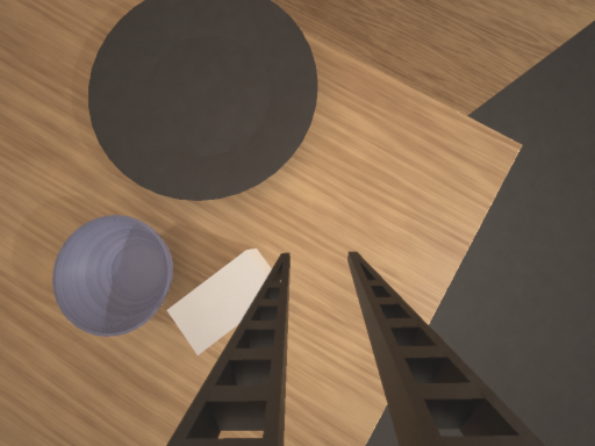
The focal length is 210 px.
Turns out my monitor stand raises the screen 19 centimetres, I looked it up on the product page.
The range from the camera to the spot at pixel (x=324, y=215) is 24.7 centimetres.
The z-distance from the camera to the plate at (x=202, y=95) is 25.7 centimetres.
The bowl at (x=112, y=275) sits 24.1 centimetres from the camera.
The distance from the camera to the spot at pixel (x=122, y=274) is 24.1 centimetres.
